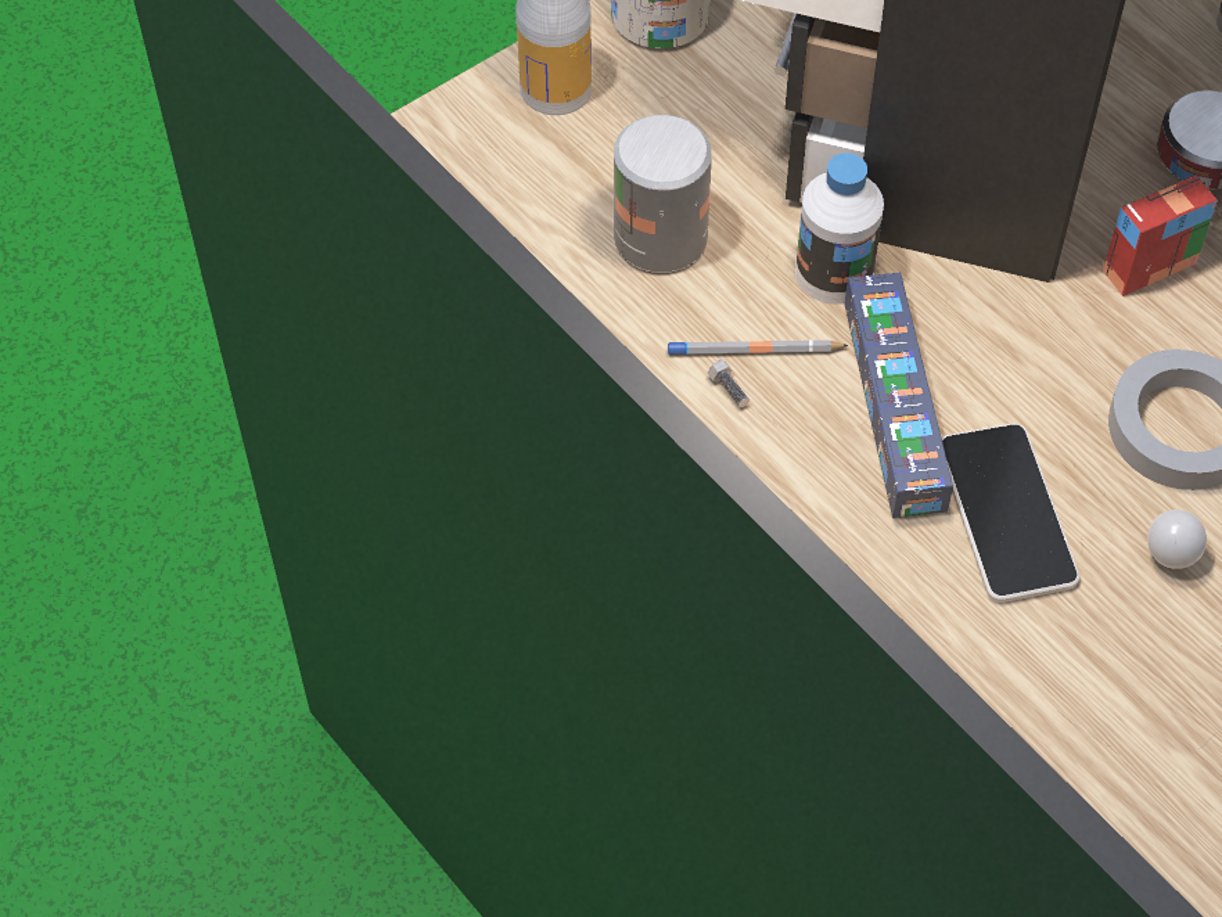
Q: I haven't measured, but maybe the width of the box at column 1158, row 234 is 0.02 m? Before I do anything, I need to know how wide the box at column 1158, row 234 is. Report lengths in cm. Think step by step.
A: Depth ≈ 176.8 cm
Edges: (1107, 258), (1213, 211)
Size in pixels = √((1213 - 1107)² + (258 - 211)²) = 116 px
Focal length ≈ 2260 px
Actual size = depth × size in pixels / focal length = 176.8 × 116 / 2260 = 9.1 cm
